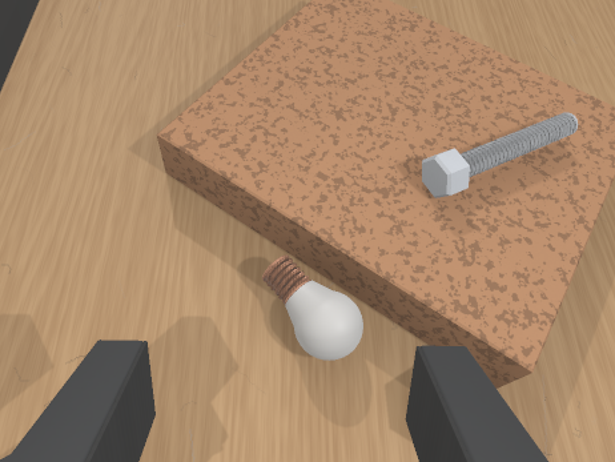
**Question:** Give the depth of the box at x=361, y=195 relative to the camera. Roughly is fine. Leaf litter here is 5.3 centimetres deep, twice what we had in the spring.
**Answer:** 18 centimetres

